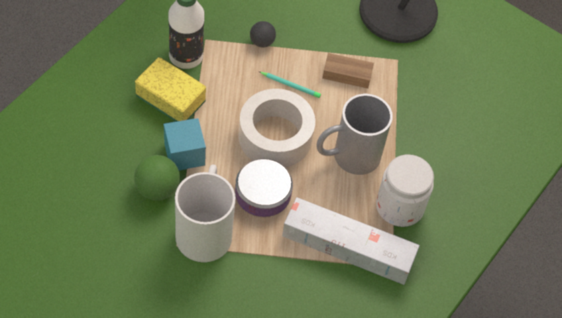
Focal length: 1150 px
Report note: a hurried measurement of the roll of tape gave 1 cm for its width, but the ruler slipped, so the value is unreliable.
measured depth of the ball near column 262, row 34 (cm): 183
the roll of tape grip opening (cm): 11
